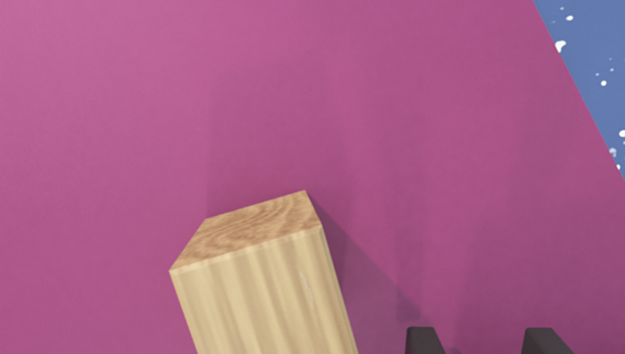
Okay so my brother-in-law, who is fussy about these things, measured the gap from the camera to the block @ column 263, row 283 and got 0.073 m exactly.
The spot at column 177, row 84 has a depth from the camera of 0.106 m.
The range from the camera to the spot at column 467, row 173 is 0.117 m.
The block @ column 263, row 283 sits 0.073 m from the camera.
